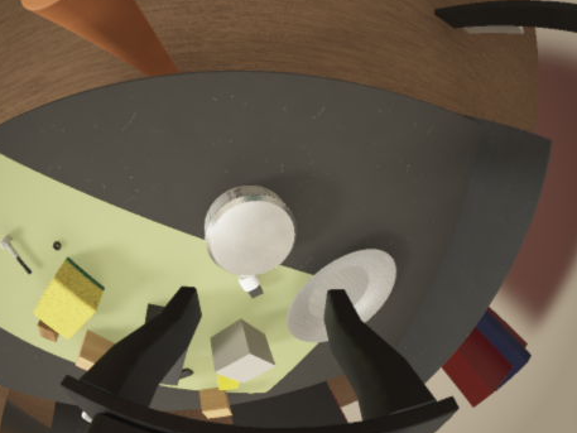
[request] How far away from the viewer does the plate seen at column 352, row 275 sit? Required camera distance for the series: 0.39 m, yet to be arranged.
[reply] 0.321 m
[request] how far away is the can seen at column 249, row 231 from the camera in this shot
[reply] 0.2 m
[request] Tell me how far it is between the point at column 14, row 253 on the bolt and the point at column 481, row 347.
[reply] 2.381 m
